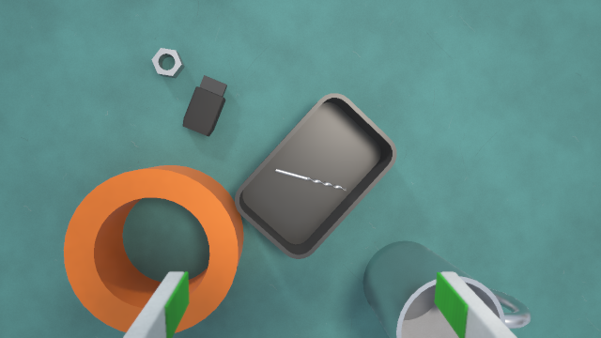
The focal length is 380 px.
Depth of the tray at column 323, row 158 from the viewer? Depth: 302 mm.
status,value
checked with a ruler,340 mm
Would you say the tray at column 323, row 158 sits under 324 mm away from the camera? no
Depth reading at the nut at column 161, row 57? That's 321 mm.
